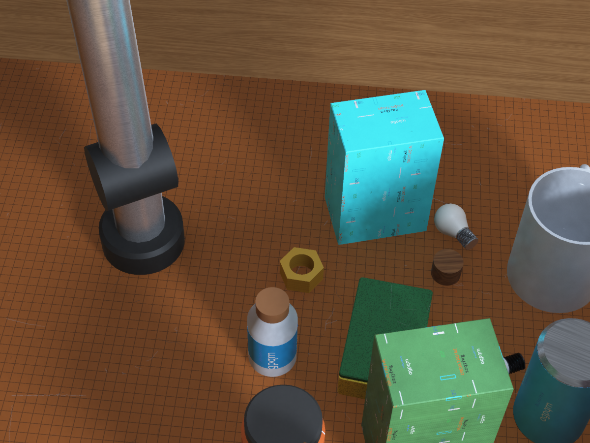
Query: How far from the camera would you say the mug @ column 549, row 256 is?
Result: 0.984 m
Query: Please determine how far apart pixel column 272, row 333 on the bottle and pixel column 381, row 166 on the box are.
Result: 0.192 m
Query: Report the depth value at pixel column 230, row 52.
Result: 2.315 m
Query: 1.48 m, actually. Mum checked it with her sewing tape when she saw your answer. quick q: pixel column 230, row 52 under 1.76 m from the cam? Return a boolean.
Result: true
